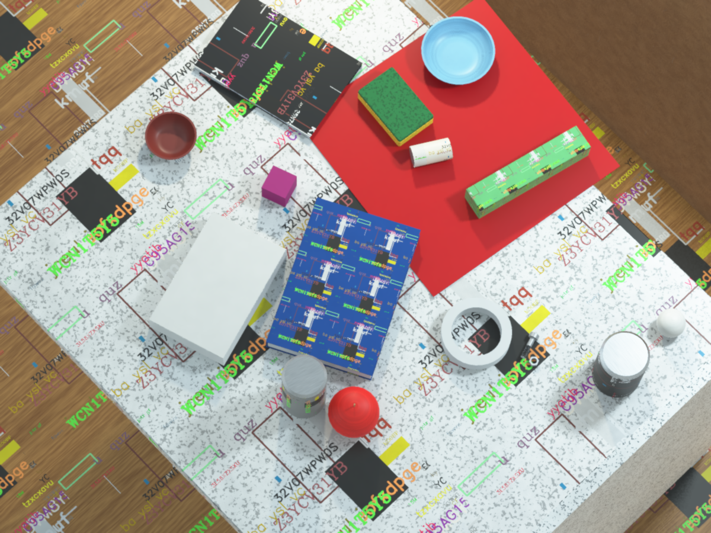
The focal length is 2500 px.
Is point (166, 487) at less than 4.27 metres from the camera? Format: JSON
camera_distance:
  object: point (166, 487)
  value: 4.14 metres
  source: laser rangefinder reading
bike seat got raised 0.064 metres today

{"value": true}

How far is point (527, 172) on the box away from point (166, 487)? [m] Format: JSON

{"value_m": 0.9}

